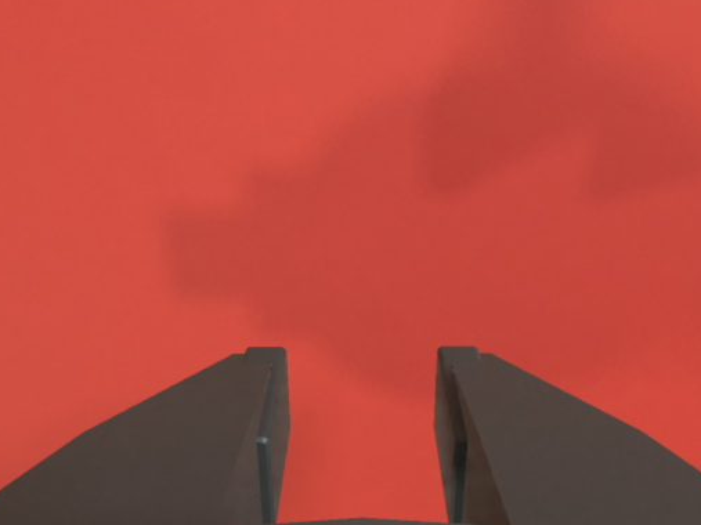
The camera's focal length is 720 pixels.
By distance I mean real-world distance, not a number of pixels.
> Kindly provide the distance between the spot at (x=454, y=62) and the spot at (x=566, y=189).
37 mm.
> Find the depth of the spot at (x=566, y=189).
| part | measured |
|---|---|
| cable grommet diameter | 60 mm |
156 mm.
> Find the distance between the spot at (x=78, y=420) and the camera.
190 mm.
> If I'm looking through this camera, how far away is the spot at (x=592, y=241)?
161 mm.
